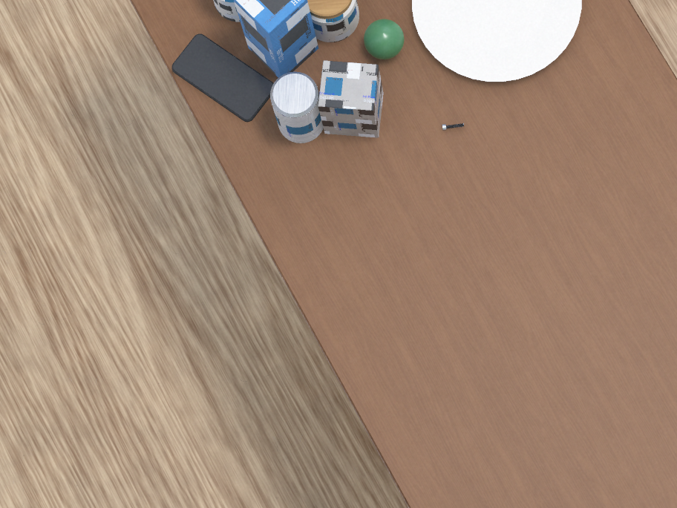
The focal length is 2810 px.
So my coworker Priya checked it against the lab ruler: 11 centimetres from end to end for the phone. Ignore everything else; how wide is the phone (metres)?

~0.05 meters

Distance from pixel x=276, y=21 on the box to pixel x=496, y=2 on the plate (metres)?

~0.28 meters

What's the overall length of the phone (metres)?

0.11 meters

